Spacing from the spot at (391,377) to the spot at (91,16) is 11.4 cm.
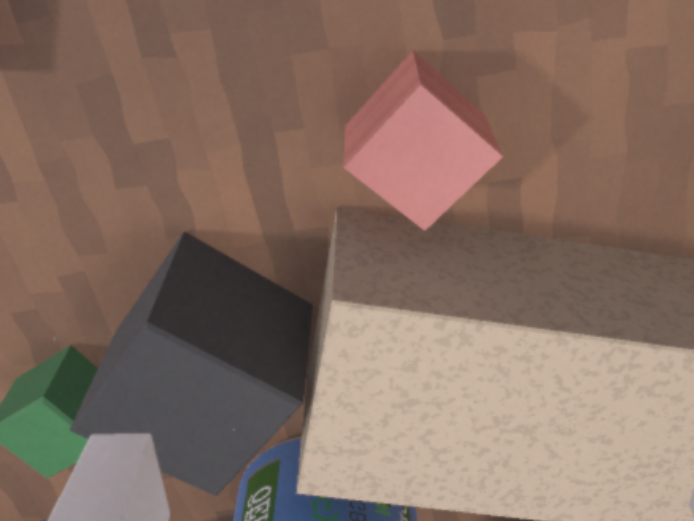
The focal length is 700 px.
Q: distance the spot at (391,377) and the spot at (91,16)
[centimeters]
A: 11.4 cm
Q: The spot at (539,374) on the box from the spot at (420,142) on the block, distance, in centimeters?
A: Approximately 6.3 cm
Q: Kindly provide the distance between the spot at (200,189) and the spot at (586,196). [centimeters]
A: Approximately 10.8 cm
